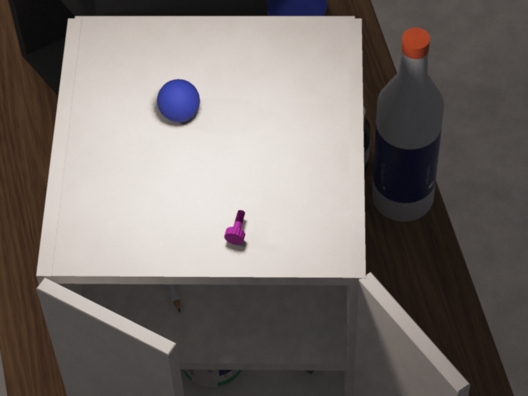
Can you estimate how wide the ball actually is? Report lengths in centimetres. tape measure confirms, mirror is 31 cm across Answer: ~4 cm.
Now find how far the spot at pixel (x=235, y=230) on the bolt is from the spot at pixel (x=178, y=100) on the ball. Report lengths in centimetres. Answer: ~15 cm.
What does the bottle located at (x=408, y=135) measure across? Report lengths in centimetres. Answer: ~7 cm.
